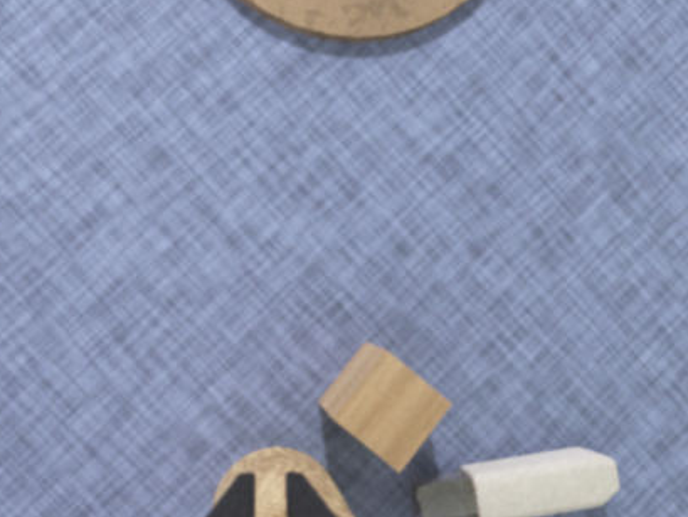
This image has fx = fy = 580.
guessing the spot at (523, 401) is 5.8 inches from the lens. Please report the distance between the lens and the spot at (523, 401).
~6.7 inches
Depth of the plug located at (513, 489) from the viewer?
~6.1 inches
